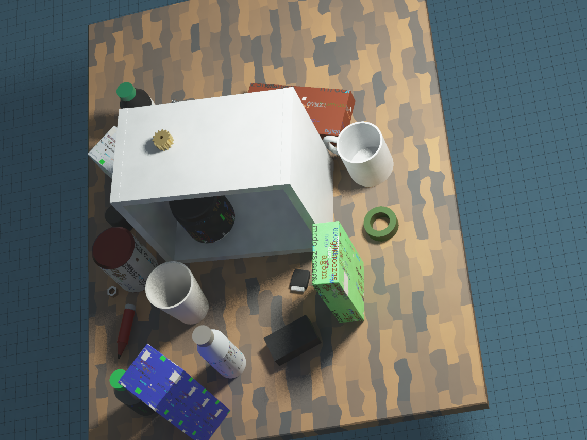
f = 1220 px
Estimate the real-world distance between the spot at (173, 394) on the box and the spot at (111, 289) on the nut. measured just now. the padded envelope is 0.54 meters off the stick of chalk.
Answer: roughly 0.36 meters
